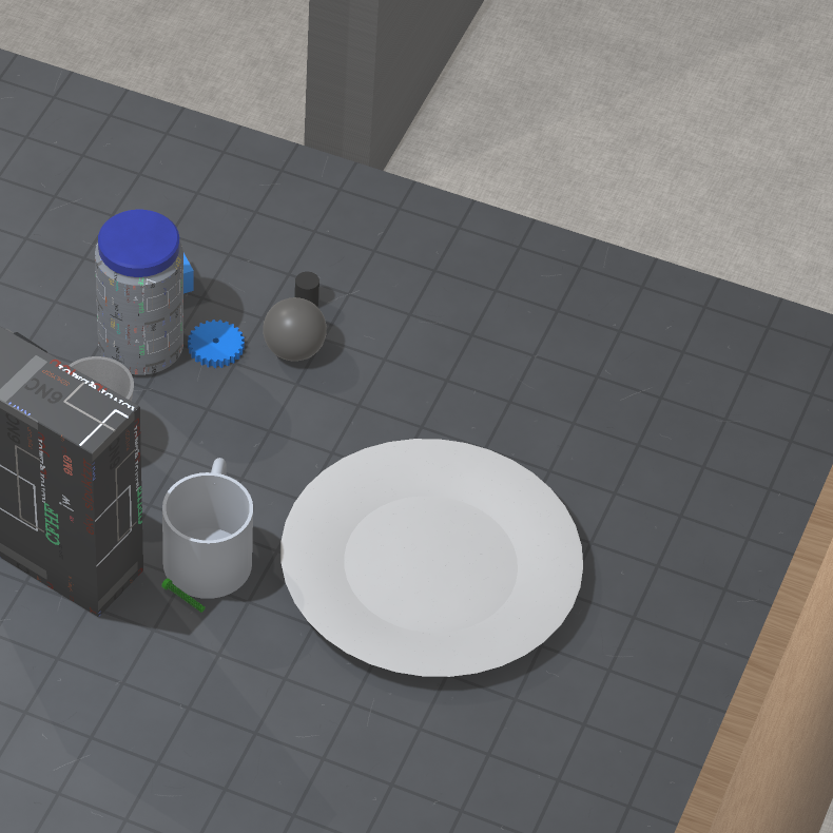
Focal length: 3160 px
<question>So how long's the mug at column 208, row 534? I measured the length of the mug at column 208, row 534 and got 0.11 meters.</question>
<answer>0.11 meters.</answer>
